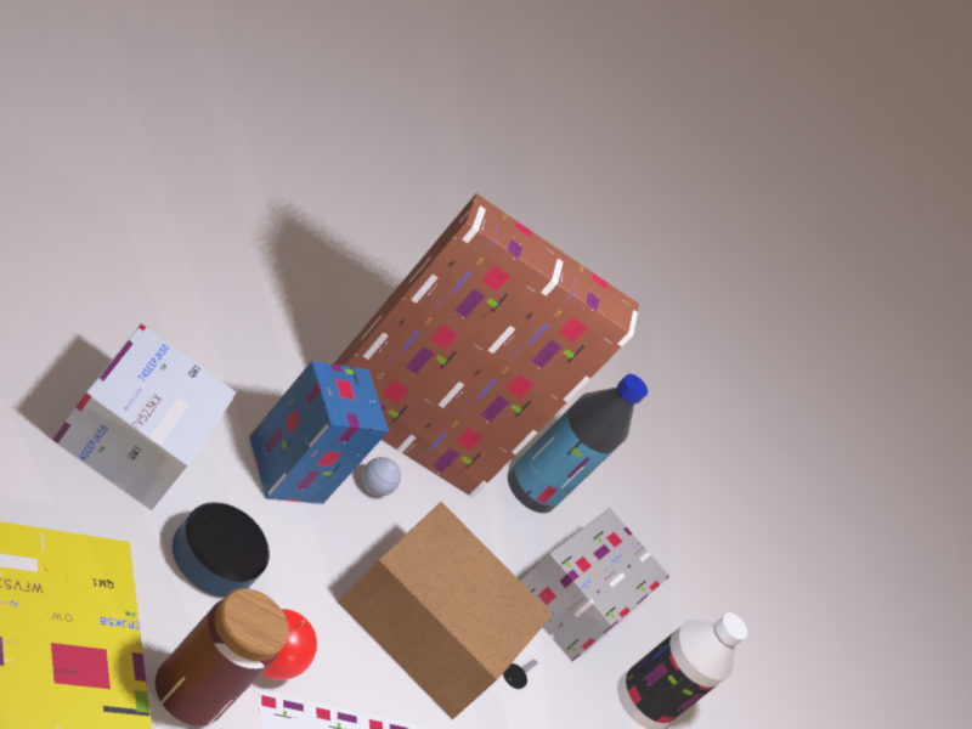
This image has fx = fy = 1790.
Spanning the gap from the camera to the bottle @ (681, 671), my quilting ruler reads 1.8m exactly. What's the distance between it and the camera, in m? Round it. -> 1.8
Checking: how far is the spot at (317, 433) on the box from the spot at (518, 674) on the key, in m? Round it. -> 0.3
